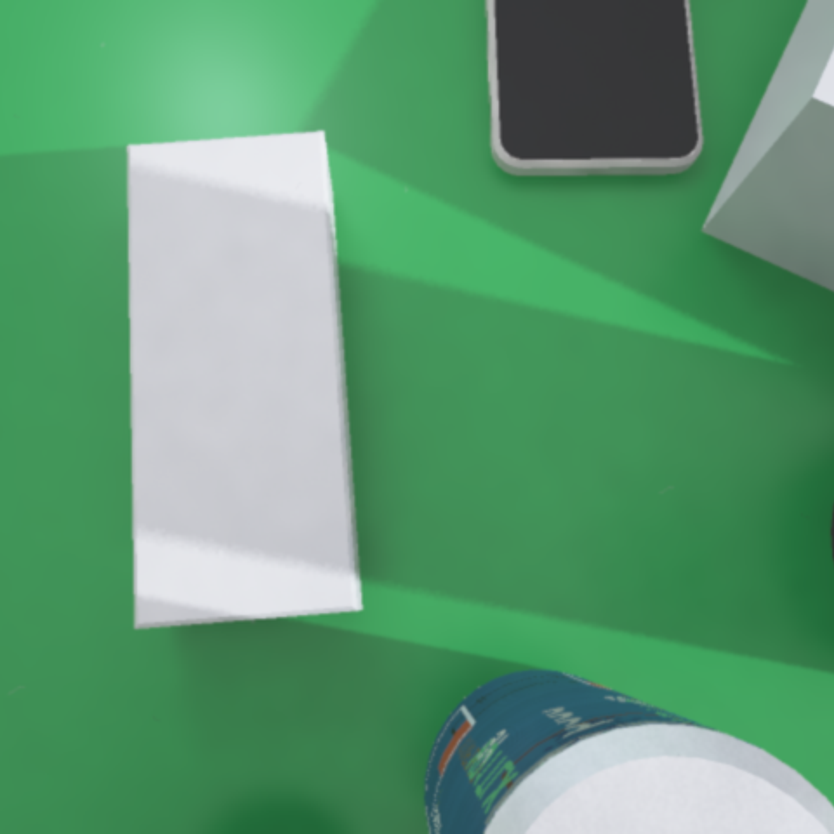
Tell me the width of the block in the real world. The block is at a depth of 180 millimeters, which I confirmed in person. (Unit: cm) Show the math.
Distance from the camera ~ 18.0 cm, as given
Edges: (131, 386), (345, 371)
Apparent size = sqrt((345 - 131)**2 + (386 - 371)**2) = 215 px
Focal length ~ 850 px
Physical size = distance from the camera * apparent size / focal length = 18.0 * 215 / 850 = 4.6 cm
